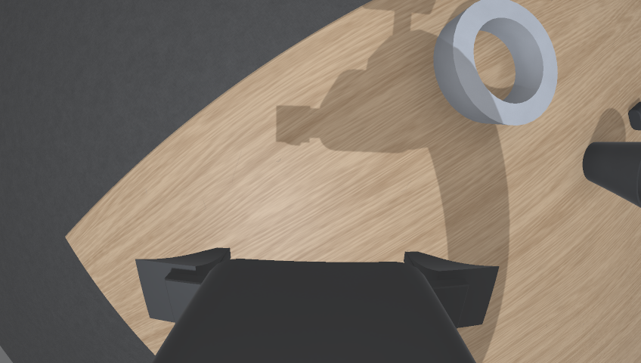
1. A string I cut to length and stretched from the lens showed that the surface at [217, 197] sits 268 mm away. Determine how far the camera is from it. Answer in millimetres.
268 mm
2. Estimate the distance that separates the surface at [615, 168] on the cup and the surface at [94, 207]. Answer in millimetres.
about 541 mm
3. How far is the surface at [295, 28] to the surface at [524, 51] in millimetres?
about 986 mm
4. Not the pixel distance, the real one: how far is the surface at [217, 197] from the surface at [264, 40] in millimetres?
about 963 mm
